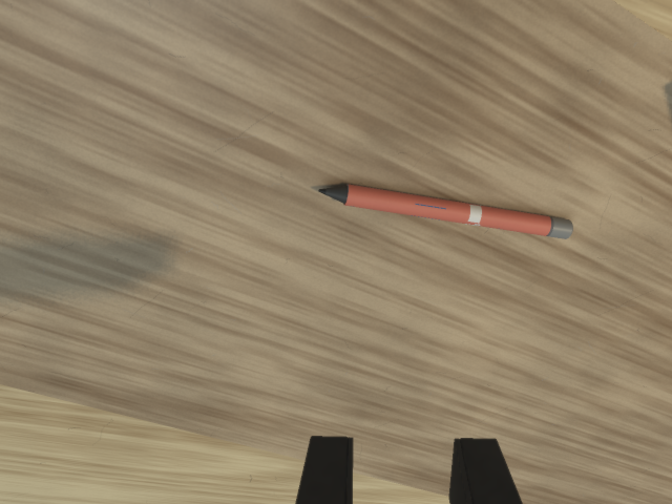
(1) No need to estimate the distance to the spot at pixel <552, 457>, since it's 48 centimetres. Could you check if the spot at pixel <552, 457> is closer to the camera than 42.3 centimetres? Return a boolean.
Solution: False
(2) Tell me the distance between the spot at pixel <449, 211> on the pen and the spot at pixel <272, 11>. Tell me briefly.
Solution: 12.2 centimetres
